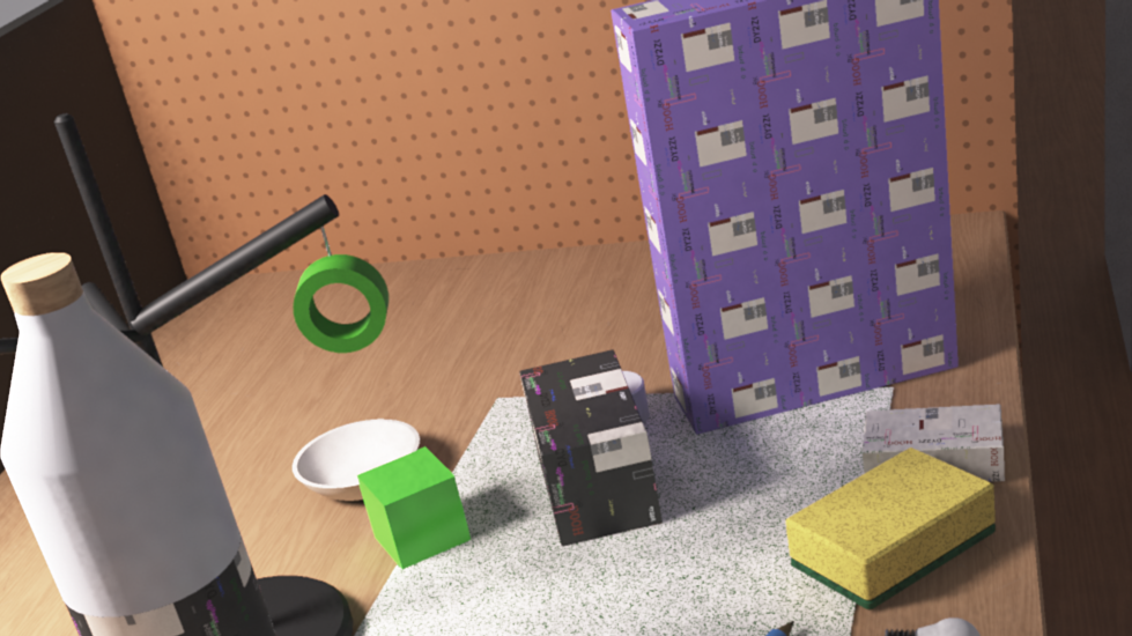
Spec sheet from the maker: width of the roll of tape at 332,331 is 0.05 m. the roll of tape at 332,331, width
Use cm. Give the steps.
Actual span ~ 5.0 cm (given)
No estimate is needed, so the answer is 5.0 cm.
